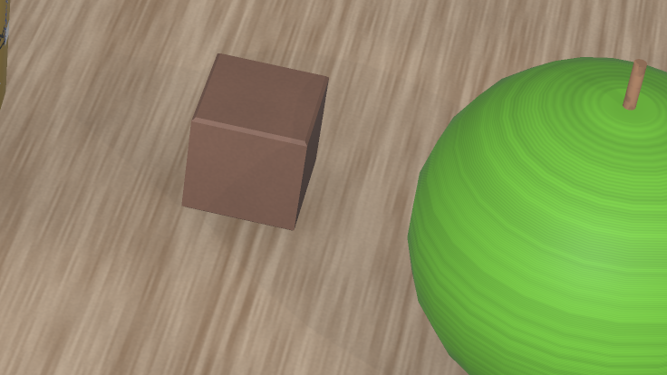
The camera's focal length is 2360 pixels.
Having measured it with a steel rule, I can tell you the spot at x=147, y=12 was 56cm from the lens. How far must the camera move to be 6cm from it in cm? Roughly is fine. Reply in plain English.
That would be 50cm.

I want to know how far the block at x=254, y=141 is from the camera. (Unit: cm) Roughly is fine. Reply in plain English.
49cm from the camera.

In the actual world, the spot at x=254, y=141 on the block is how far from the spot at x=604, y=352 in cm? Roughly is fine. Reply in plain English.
Straight line: 10cm.

